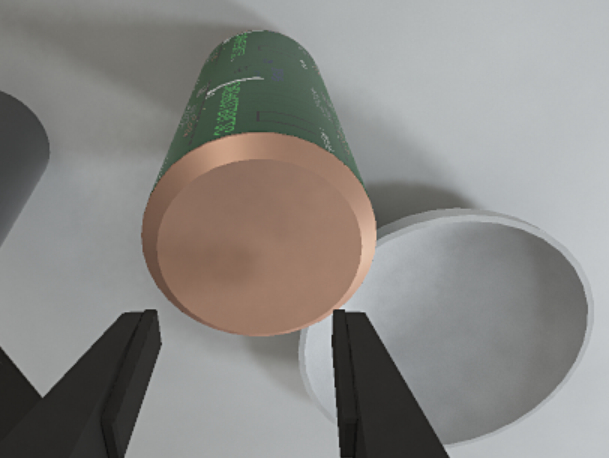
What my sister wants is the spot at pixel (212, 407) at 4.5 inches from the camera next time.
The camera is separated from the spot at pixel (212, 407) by 12.9 inches.
